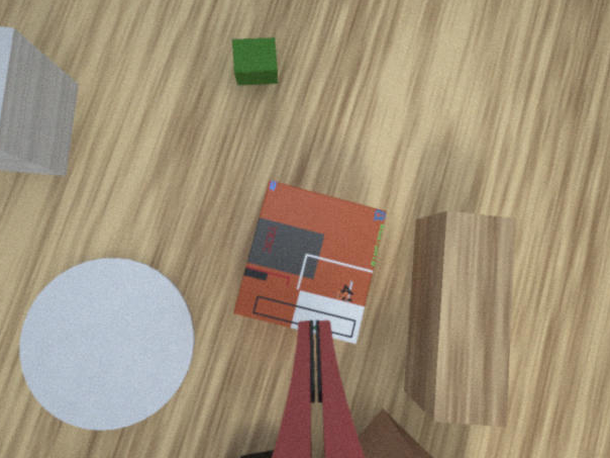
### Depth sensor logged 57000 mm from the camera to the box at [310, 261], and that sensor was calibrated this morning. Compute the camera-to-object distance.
Roughly 212 mm. The 57000 mm figure must have the wrong number or unit.

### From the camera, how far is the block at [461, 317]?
210 mm

